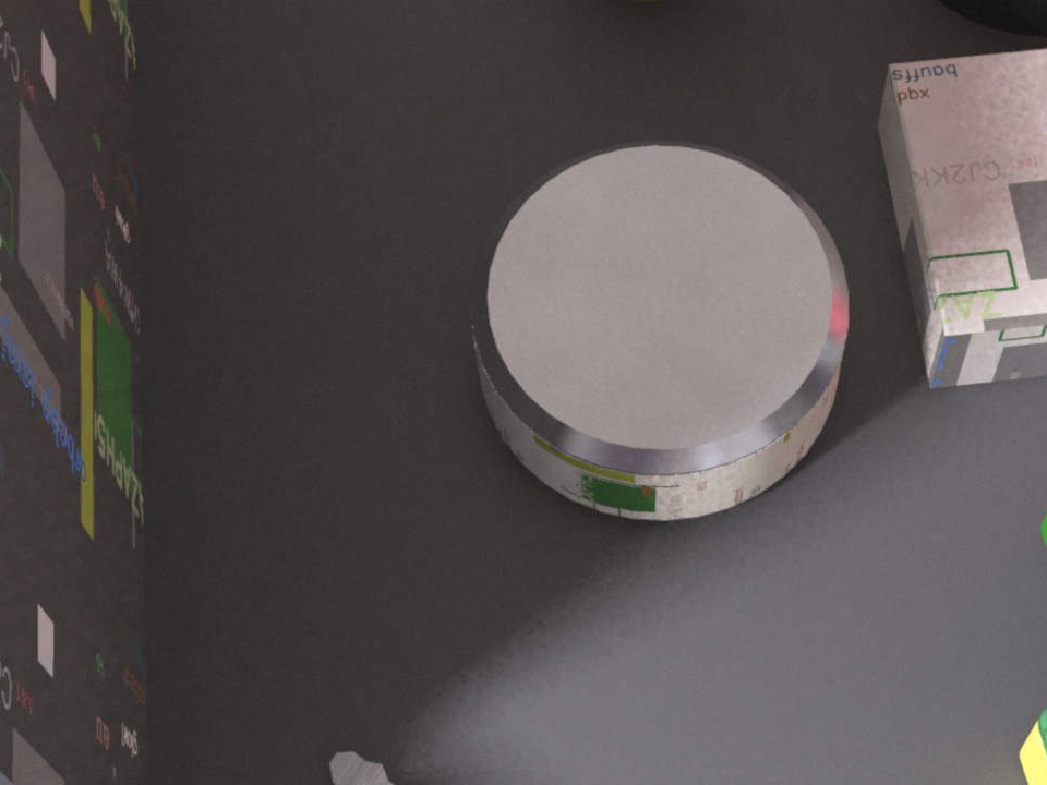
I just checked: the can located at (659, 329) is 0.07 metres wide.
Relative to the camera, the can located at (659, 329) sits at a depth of 0.38 metres.
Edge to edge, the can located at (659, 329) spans 0.07 metres.
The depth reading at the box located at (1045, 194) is 0.4 metres.
